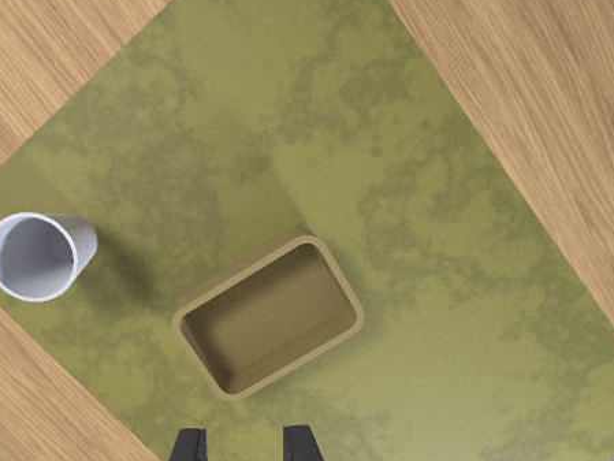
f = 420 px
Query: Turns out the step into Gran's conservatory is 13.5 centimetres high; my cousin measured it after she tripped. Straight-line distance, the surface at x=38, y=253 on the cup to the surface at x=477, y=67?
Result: It comes to 42.3 centimetres.
